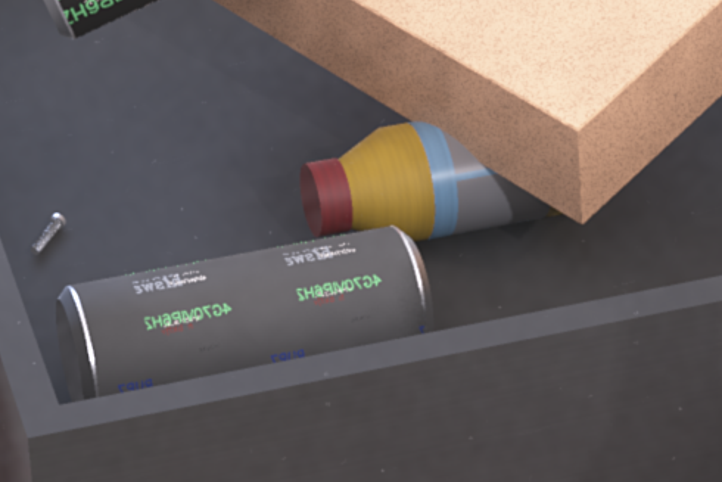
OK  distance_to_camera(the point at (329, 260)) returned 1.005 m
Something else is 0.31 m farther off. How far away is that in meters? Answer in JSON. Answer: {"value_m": 1.315}
